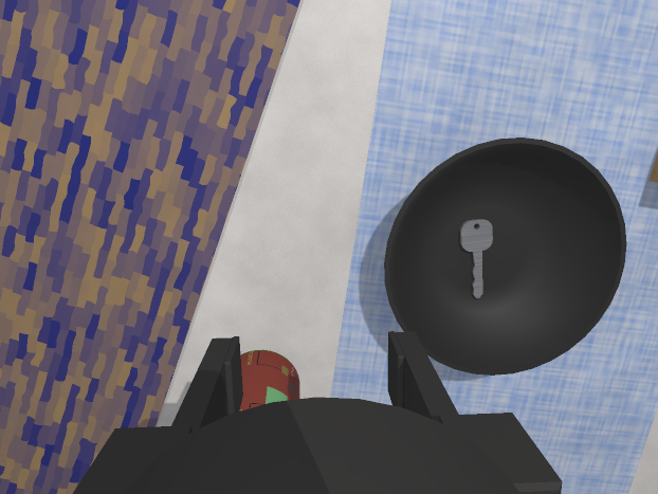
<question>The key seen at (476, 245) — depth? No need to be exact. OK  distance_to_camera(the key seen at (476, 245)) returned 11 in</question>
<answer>You said it's 11 in.</answer>
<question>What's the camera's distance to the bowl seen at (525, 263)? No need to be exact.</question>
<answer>It's 11 in away.</answer>
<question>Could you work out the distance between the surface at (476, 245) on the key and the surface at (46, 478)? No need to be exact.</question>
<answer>Straight line: 41 in.</answer>
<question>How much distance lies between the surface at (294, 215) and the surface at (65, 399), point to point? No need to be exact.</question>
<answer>It comes to 34 in.</answer>
